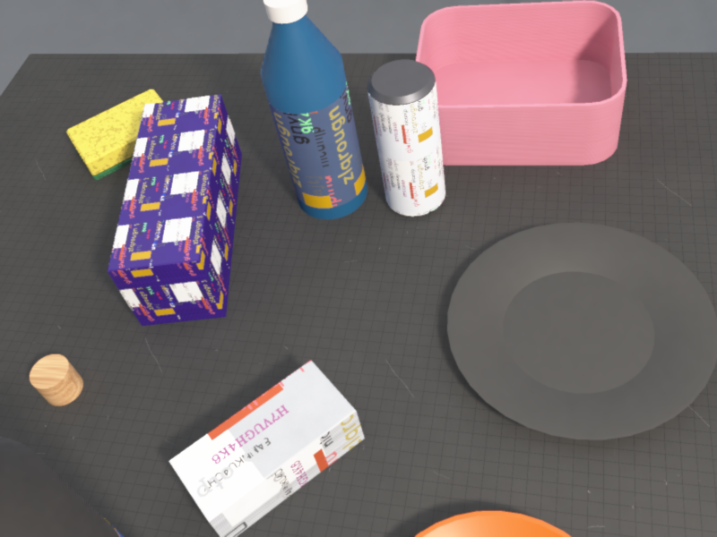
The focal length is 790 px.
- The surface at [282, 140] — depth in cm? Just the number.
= 65.3
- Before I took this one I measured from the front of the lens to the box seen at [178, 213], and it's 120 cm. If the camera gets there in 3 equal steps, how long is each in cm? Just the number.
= 40
